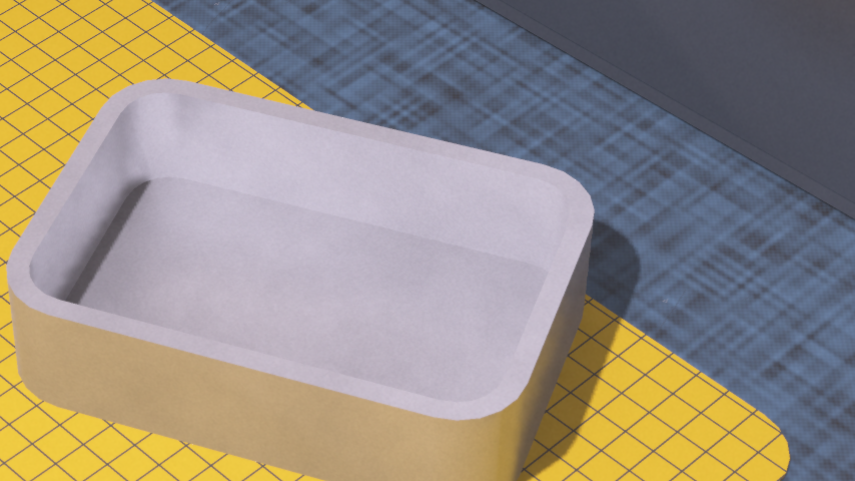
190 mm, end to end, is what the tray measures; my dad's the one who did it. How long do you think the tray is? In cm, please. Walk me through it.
True span ~ 19.0 cm (your figure)
No estimate is needed, so the answer is 19.0 cm.
